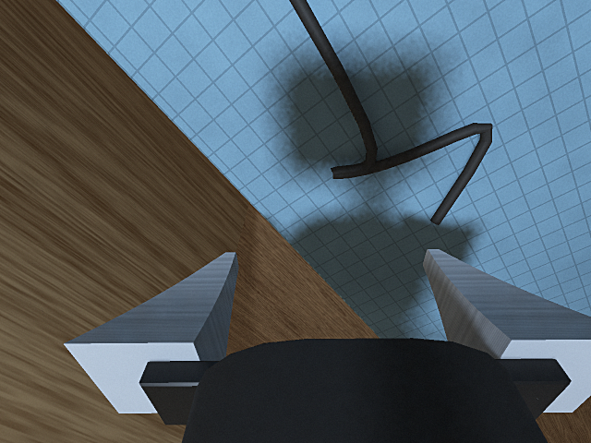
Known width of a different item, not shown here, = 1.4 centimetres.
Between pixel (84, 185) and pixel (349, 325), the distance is 142.5 centimetres.
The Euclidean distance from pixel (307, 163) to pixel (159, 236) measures 48.5 centimetres.
